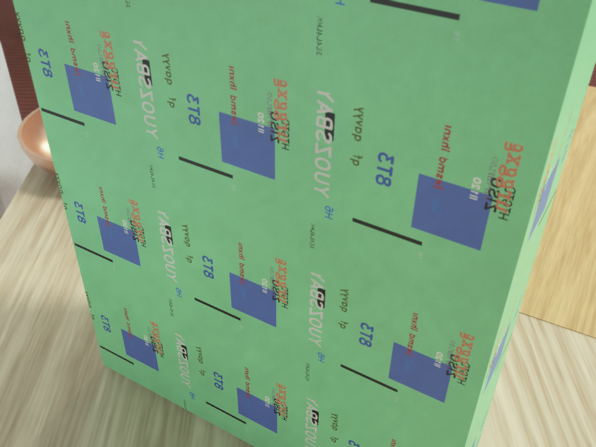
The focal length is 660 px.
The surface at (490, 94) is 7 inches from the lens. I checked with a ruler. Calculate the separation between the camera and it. You said it's 7 inches.
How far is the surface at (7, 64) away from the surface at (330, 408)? Straight line: 97.1 inches.
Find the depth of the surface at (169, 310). Depth: 12.6 inches.
